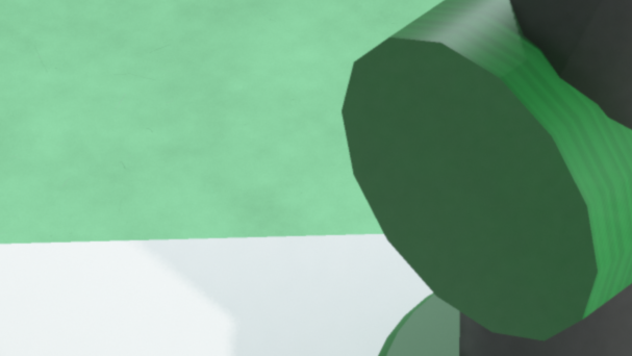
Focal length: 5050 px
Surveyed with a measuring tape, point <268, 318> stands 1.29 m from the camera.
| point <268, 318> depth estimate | 1.29 m. |
